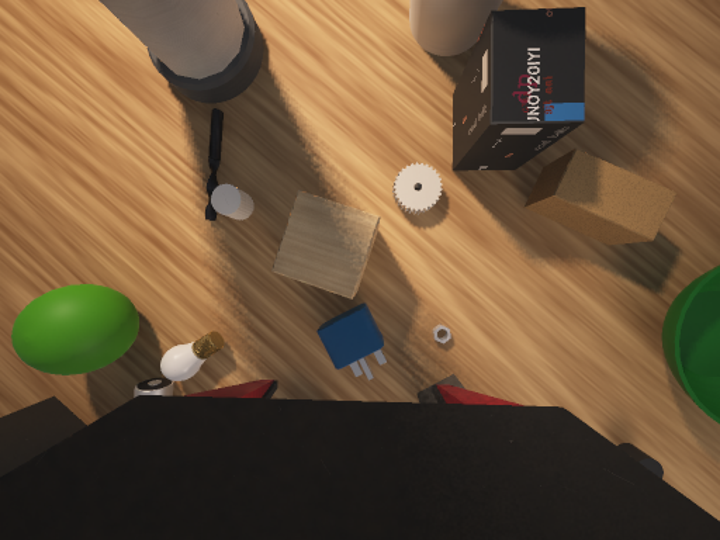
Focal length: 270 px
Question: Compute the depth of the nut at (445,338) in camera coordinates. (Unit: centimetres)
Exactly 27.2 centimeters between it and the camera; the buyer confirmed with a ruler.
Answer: 27.2 centimeters

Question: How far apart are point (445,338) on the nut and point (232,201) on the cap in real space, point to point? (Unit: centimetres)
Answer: roughly 24.6 centimeters

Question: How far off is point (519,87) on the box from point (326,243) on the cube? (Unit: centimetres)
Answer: roughly 17.2 centimeters

